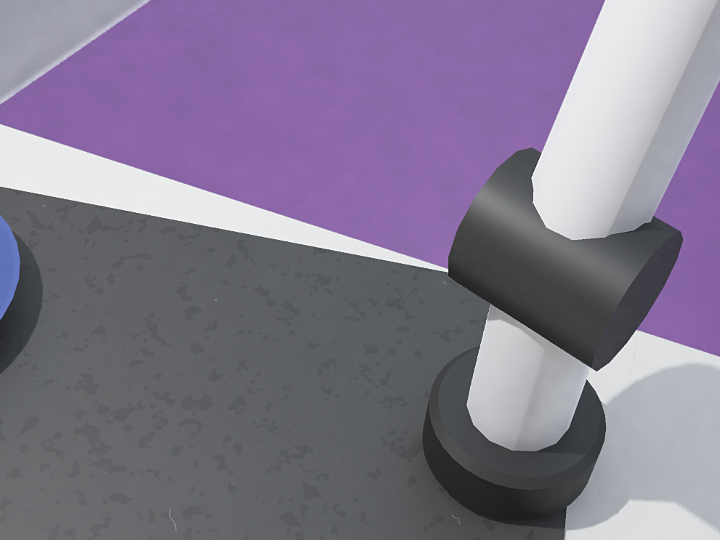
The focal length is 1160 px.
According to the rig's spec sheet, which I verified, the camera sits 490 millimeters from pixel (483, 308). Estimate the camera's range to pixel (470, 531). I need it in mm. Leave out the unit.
417

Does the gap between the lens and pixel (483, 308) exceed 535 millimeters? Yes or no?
No.

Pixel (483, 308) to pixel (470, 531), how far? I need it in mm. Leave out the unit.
107

